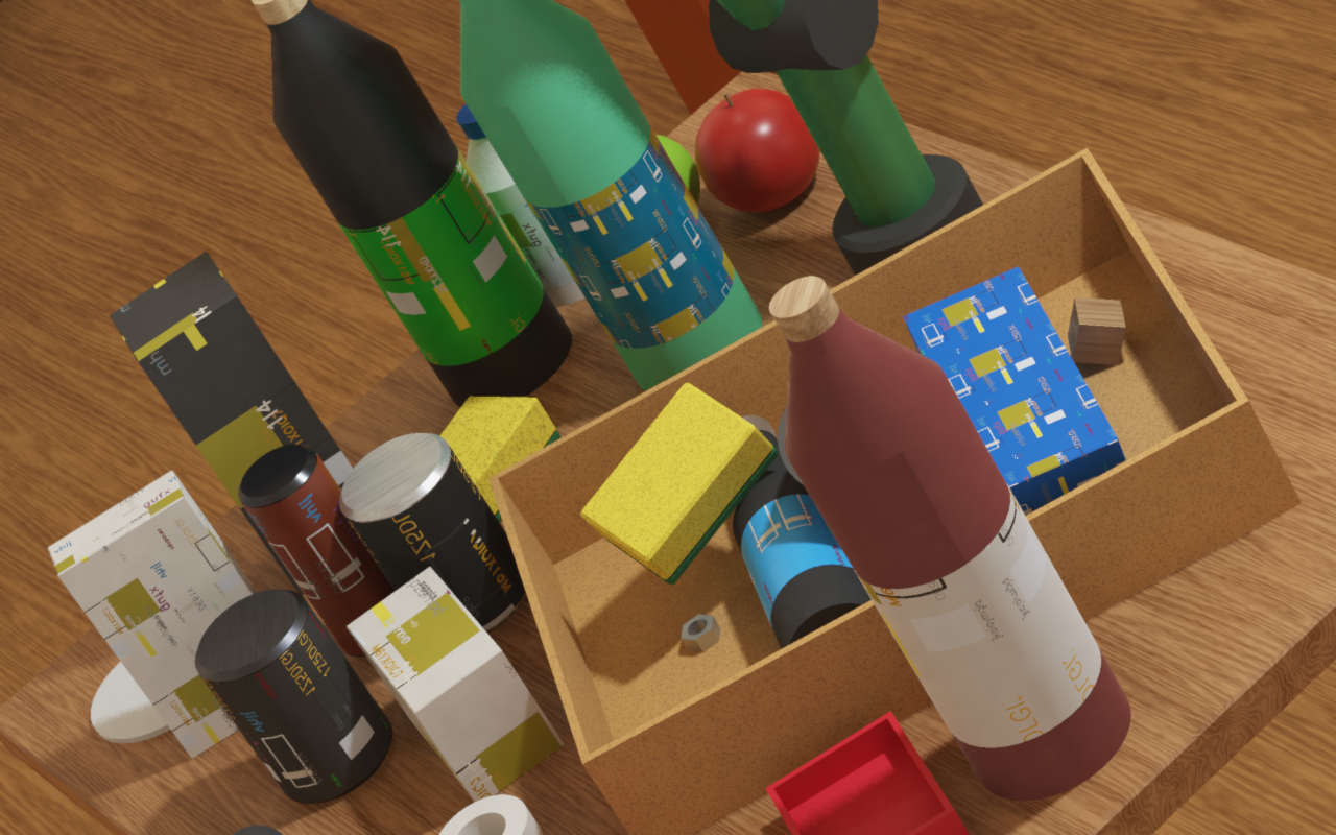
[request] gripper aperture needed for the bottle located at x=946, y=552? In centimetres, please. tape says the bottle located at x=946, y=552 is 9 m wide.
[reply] About 9 cm, going by the photo. Is 9 m a typo?
